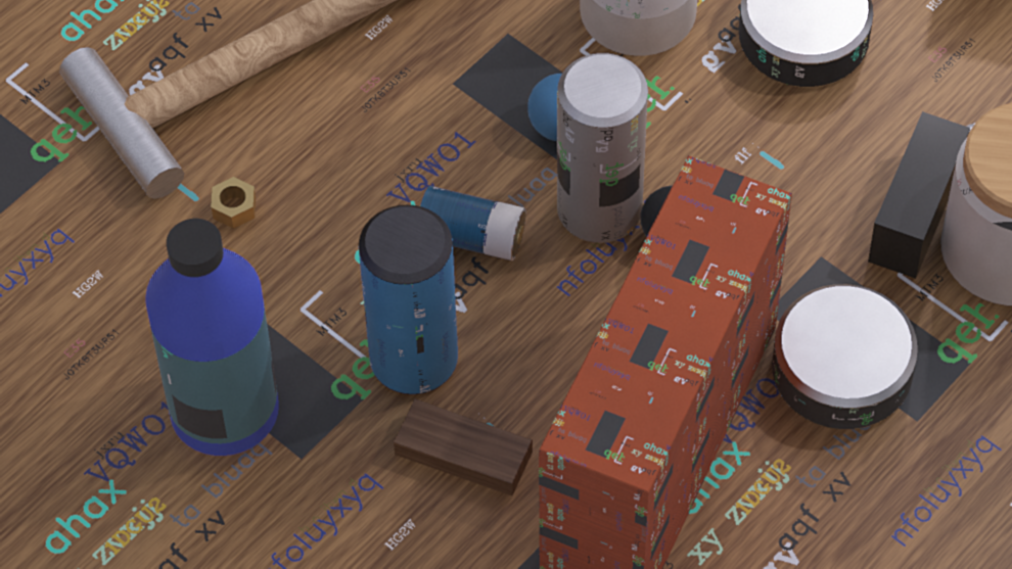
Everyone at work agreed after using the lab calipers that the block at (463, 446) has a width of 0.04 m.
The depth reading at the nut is 2.16 m.
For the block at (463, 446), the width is 0.04 m.
